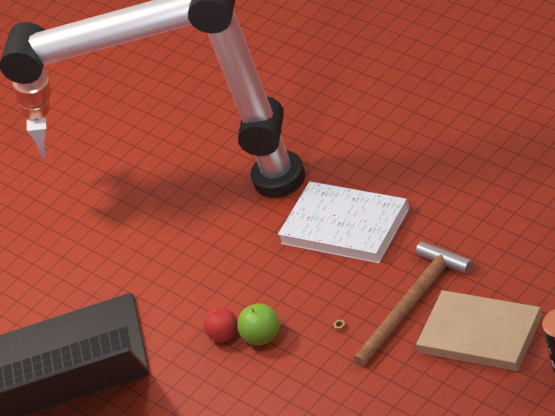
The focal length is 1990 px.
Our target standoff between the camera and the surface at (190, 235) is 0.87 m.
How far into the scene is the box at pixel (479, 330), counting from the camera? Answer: About 3.48 m.
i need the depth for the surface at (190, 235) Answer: About 3.86 m.
